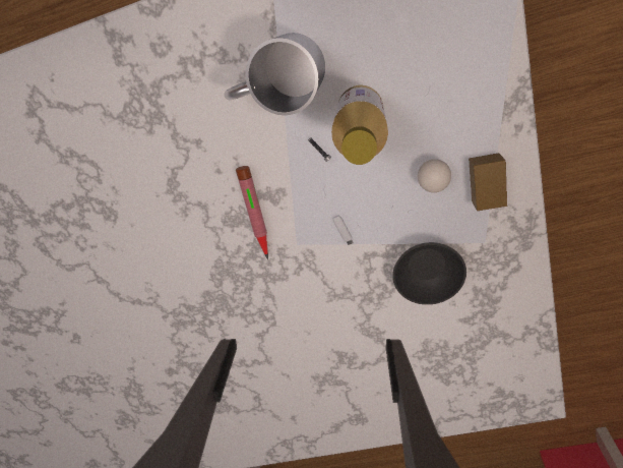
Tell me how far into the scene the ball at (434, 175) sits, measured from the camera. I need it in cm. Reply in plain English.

49.6 cm or so.

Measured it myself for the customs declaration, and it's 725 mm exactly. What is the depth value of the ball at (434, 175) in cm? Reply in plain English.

72.5 cm, going by the figure you gave.

